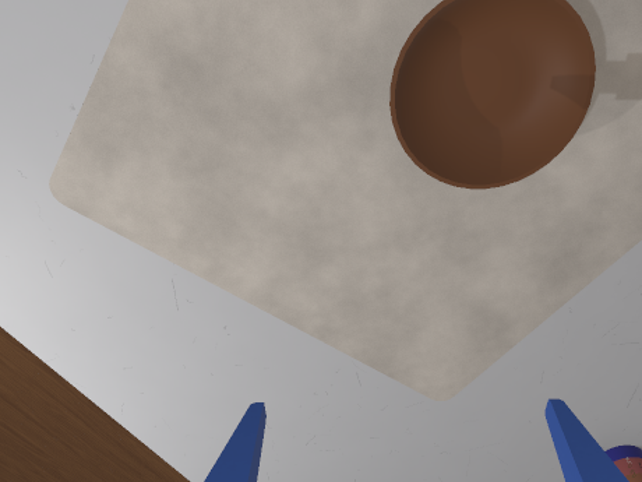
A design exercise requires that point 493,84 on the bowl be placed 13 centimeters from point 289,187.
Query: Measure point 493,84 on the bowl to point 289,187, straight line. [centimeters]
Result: 15
